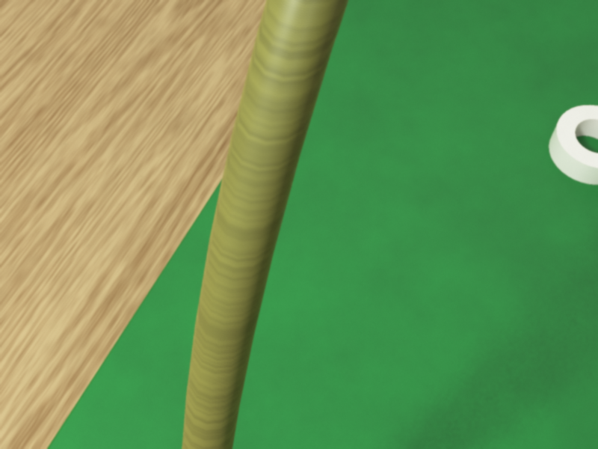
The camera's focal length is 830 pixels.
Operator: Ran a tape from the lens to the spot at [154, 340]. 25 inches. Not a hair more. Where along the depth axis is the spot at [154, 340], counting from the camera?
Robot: 25 inches
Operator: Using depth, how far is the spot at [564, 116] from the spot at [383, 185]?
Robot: 7 inches
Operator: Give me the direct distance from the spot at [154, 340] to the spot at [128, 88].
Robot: 52.4 inches
